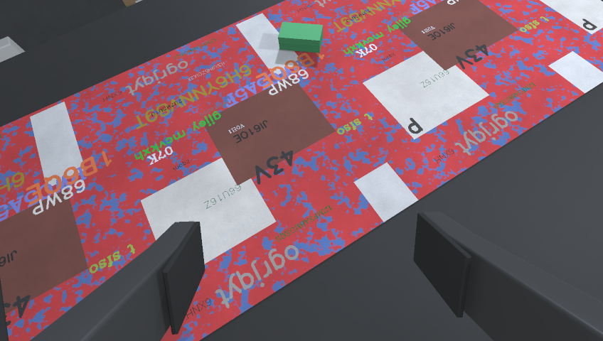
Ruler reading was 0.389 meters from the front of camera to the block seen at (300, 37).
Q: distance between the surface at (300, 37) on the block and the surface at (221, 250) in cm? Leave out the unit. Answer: 27.9
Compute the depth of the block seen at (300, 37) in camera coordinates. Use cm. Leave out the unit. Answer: 38.9
